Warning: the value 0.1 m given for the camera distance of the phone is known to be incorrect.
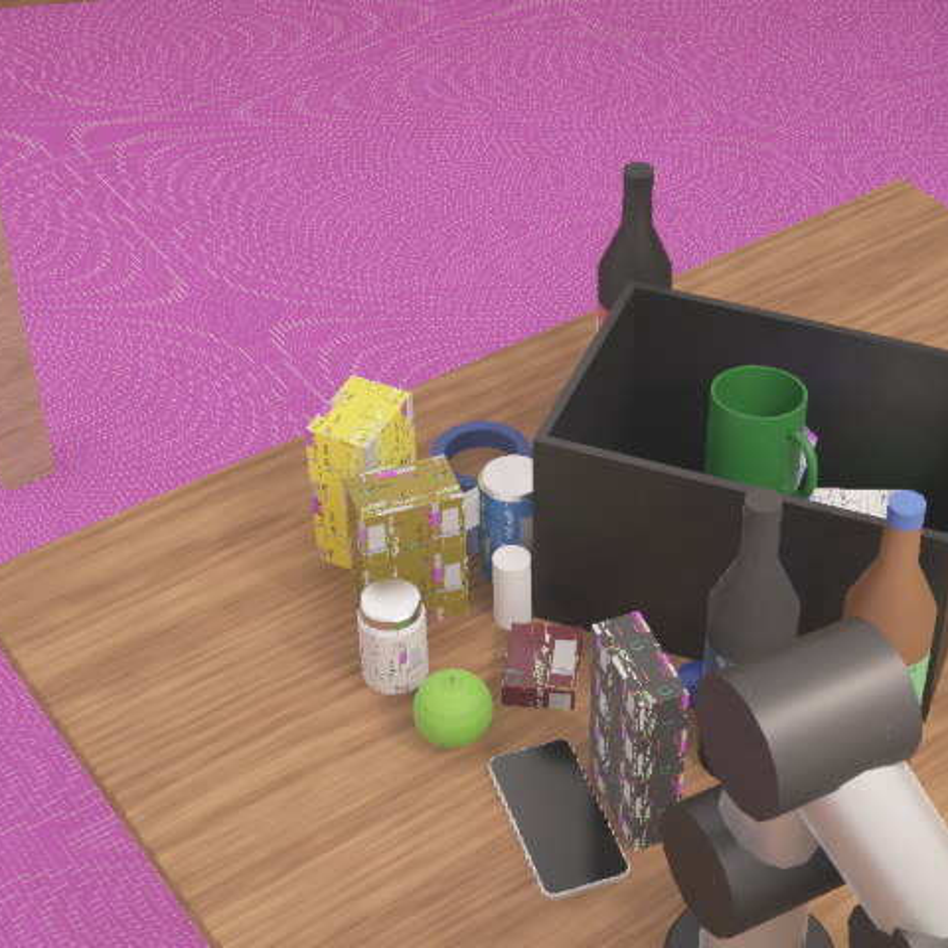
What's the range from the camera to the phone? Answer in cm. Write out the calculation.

Physical size ≈ 7.6 cm
Endpoints: (518, 836), (598, 801)
Size in pixels = sqrt((598 - 518)^2 + (836 - 801)^2) = 87 px
Focal length ≈ 2000 px
Depth = focal length * physical size / size in pixels = 2000 * 7.6 / 87 = 174.7 cm
